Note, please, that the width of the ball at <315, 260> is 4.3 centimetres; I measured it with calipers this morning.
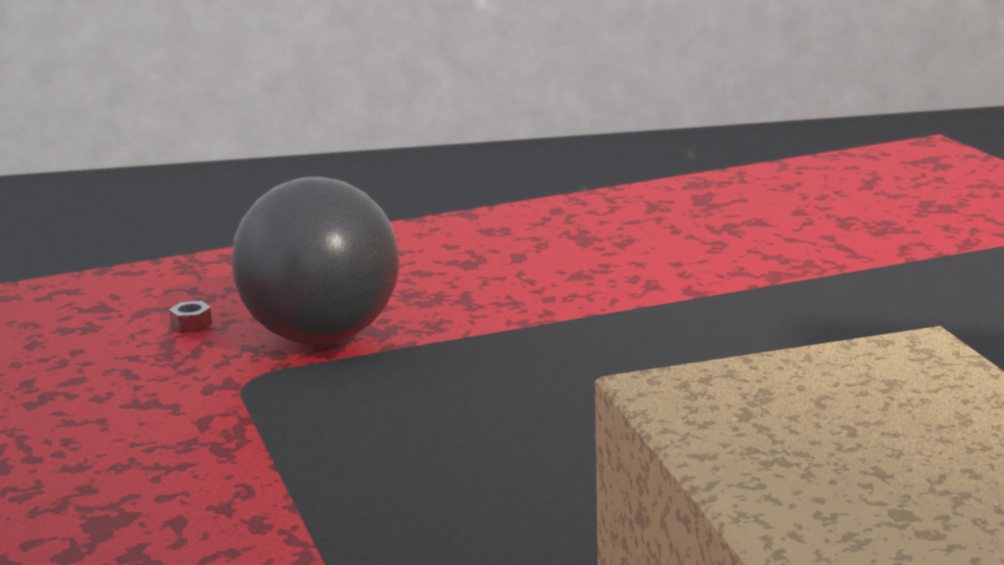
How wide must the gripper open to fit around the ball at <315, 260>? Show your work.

True span = 4.3 cm (your figure)
So the width is 4.3 cm.
